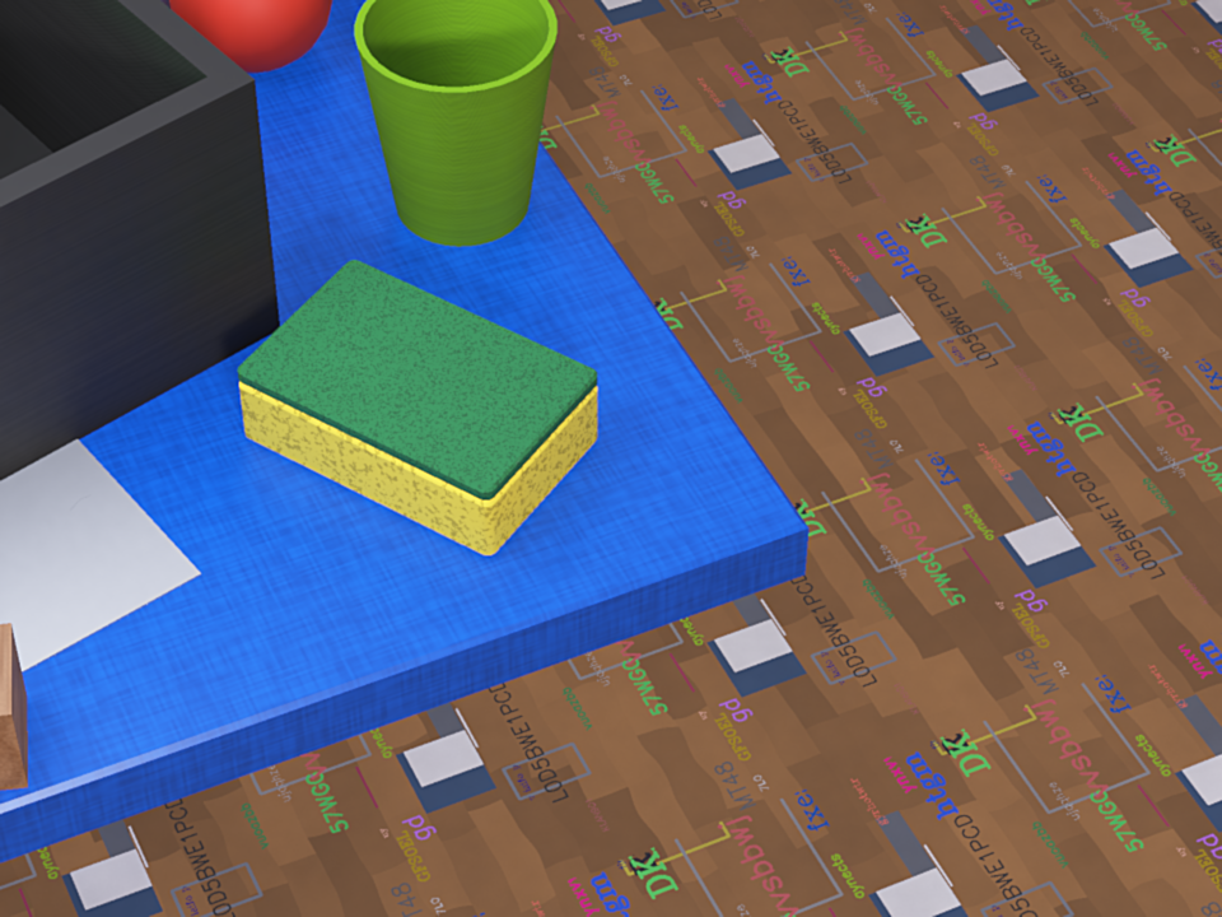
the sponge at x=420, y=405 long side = 4.6 in
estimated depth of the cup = 42.6 in
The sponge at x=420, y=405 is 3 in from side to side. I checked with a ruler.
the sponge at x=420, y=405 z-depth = 39.8 in
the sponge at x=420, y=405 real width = 3 in
